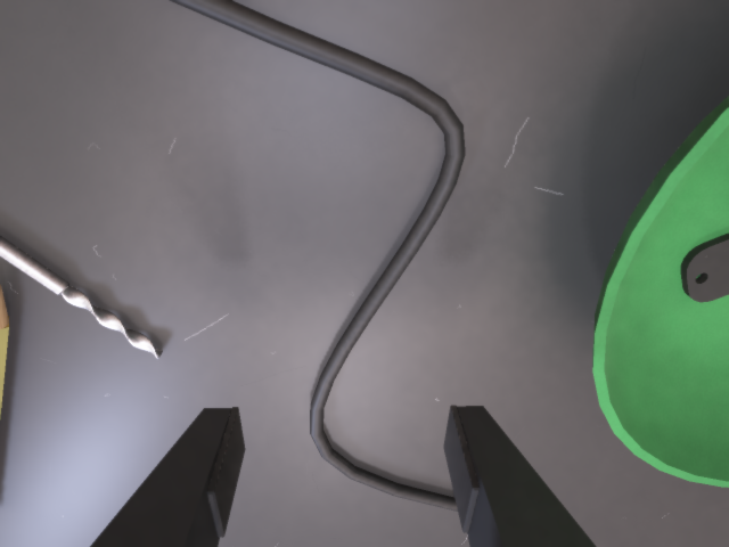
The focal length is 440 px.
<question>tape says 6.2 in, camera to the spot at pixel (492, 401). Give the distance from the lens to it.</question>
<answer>6.2 in</answer>
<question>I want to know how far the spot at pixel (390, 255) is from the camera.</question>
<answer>~5 in</answer>
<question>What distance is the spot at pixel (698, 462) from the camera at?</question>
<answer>~5.3 in</answer>
